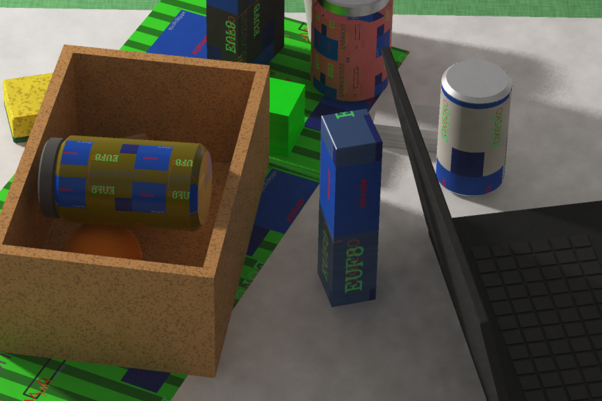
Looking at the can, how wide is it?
0.06 m.

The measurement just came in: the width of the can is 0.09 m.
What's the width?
0.09 m.

